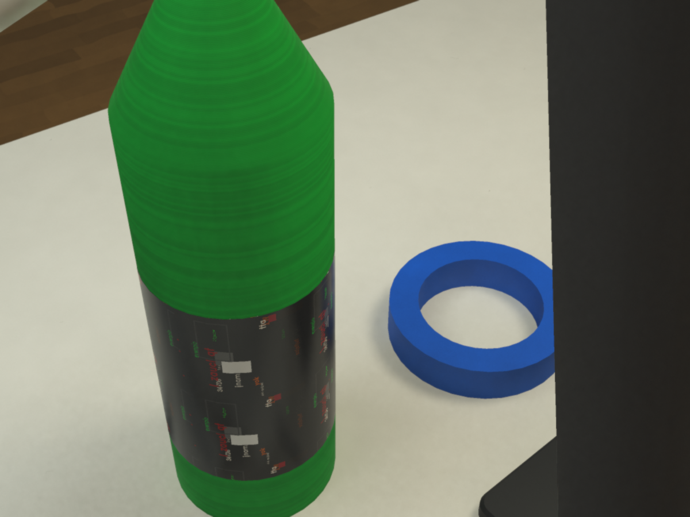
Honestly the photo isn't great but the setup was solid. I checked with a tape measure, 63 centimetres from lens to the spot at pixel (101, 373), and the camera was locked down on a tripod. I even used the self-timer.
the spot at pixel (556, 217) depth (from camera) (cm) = 19.1
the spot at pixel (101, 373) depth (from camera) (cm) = 63
